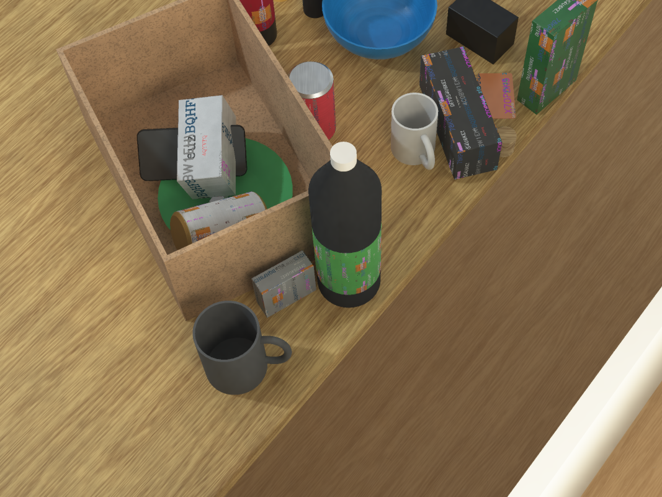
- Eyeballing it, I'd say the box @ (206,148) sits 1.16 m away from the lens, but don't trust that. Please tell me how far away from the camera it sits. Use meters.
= 1.46
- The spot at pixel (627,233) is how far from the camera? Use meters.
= 2.54
